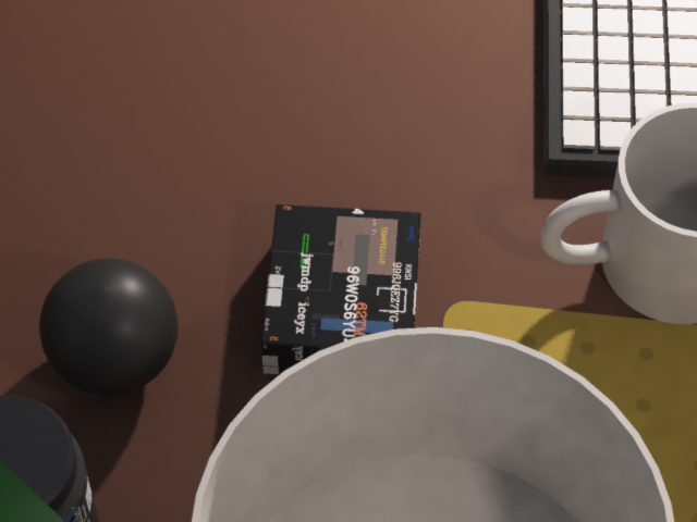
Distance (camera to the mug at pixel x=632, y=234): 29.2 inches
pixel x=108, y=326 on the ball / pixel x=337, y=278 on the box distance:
3.6 inches.
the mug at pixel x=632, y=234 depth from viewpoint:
29.2 inches.
